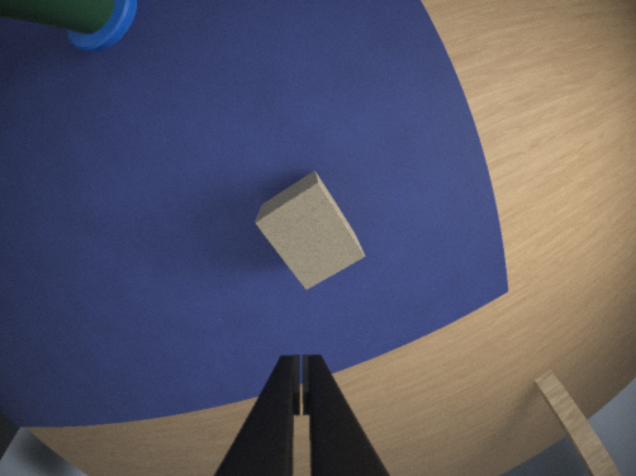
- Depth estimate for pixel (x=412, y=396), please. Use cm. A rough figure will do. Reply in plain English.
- Pixel (x=412, y=396) sits about 150 cm away.
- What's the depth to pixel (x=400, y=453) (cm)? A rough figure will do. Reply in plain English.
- Roughly 182 cm.
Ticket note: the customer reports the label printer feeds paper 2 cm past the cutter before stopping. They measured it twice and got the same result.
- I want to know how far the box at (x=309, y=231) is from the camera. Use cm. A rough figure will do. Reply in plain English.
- About 26 cm.
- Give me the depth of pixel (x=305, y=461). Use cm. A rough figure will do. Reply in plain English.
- 177 cm from the camera.
